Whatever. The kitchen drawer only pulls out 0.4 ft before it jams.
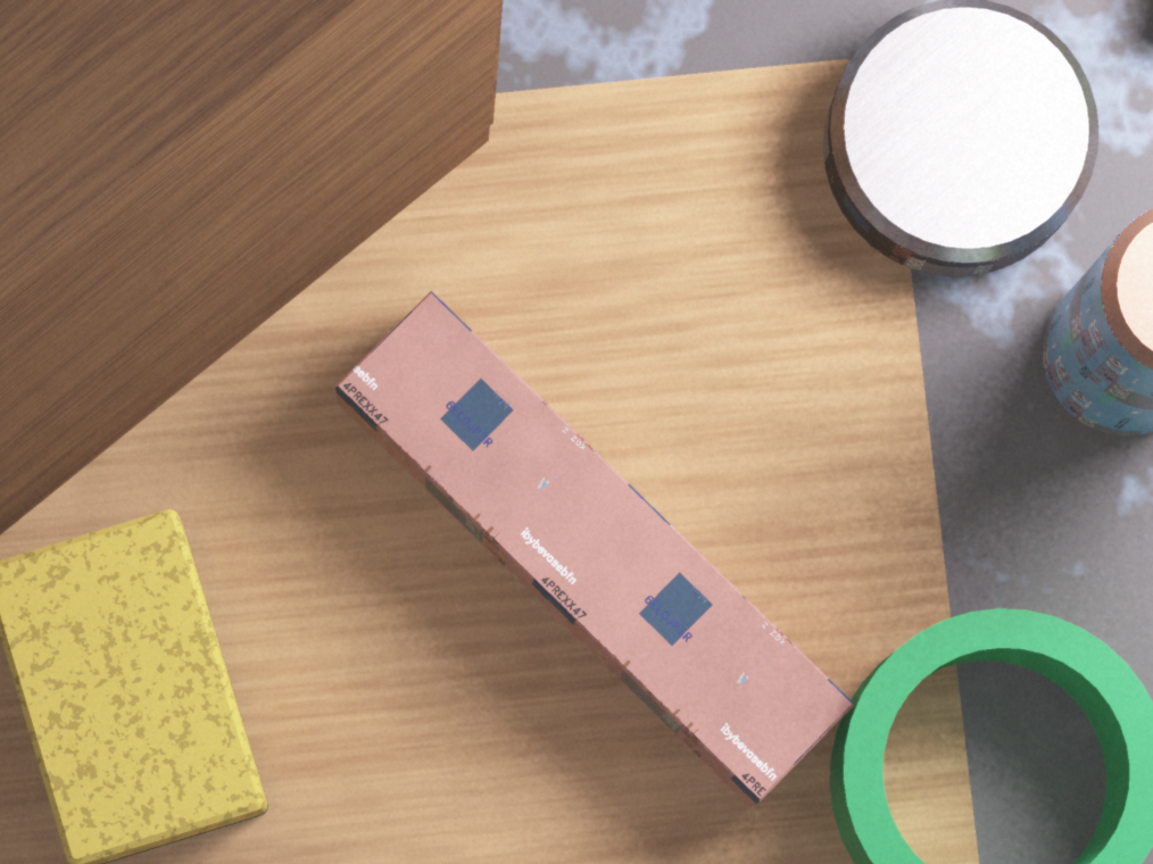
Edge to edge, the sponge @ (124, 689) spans 0.2 ft.
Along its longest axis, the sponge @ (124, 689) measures 0.3 ft.
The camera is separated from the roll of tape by 4.6 ft.
